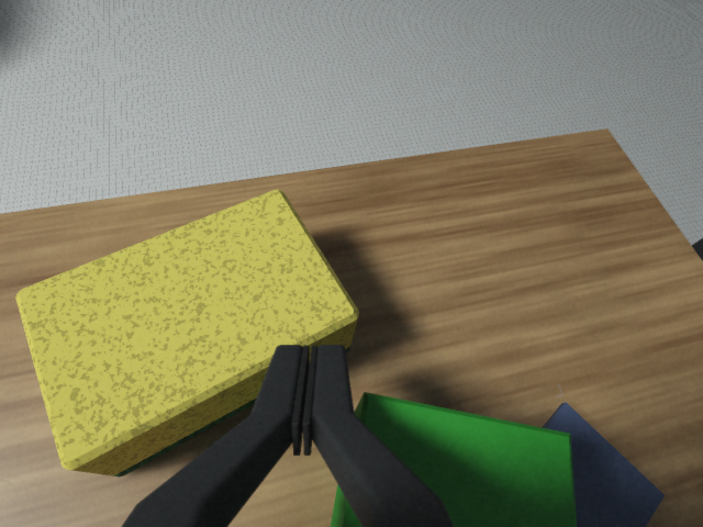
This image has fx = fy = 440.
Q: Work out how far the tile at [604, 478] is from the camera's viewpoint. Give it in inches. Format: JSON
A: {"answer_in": 6.5}
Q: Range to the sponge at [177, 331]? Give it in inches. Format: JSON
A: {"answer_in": 5.6}
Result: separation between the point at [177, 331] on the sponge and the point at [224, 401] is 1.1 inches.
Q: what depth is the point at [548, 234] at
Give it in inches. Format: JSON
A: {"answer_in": 8.7}
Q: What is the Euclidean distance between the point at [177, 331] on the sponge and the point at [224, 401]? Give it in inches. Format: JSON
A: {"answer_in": 1.1}
